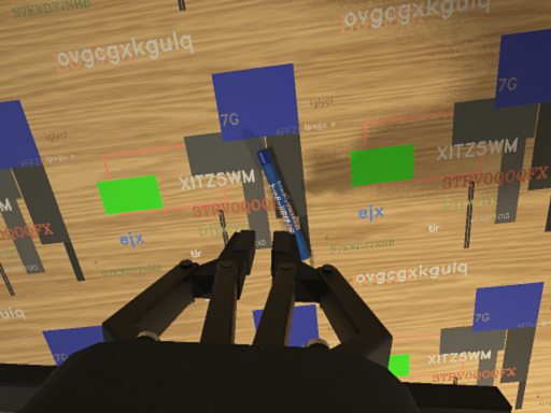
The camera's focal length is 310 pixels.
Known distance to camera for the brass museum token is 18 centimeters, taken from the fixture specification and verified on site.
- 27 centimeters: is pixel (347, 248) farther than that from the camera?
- No.
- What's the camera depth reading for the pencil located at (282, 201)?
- Roughly 20 centimeters.
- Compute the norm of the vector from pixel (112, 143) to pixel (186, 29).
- Roughly 9 centimeters.
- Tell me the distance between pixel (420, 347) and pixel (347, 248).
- Roughly 11 centimeters.
